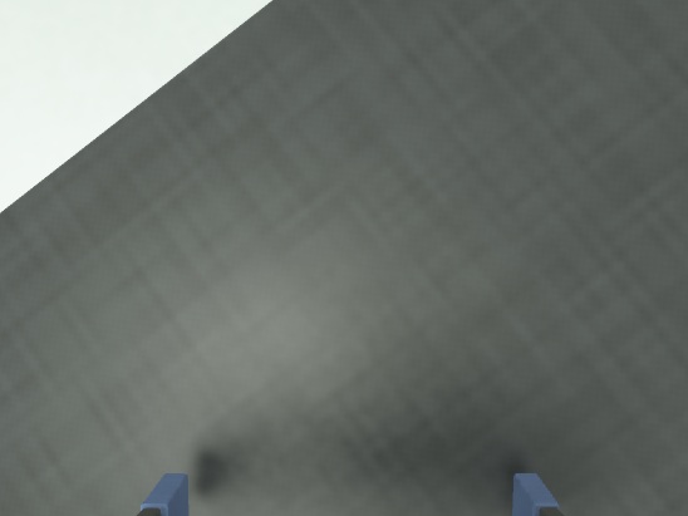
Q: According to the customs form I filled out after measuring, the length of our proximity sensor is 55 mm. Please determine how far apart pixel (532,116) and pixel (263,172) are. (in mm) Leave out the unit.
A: 88
